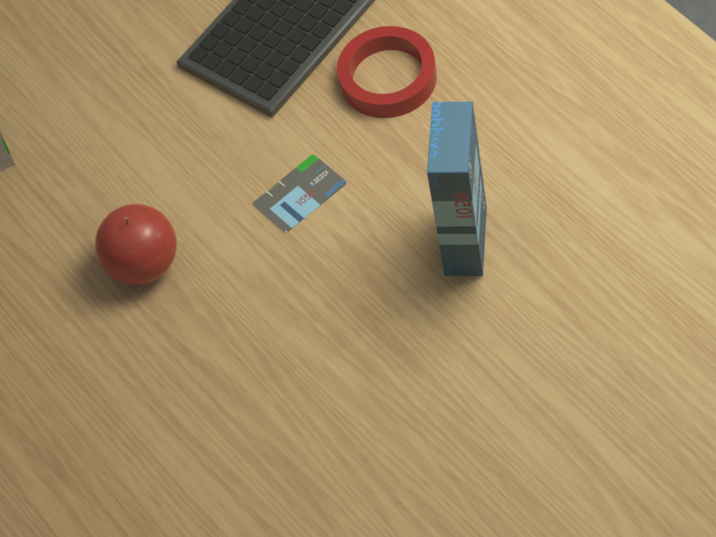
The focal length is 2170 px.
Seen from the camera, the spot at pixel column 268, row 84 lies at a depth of 2.29m.
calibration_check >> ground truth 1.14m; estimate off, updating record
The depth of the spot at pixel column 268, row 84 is 1.14m.
